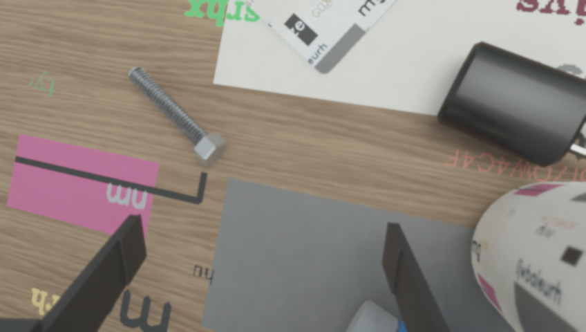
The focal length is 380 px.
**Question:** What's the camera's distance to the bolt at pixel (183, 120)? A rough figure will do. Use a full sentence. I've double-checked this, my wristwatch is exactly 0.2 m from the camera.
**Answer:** The depth of the bolt at pixel (183, 120) is 0.16 m.

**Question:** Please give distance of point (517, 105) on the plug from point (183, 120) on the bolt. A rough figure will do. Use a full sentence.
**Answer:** The distance from point (517, 105) on the plug to point (183, 120) on the bolt is 0.13 m.

